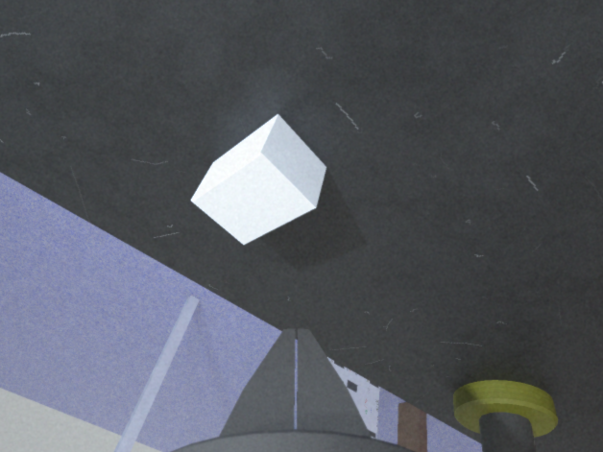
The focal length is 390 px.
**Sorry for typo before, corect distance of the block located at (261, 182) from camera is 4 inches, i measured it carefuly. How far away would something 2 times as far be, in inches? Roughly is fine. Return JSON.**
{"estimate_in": 8}

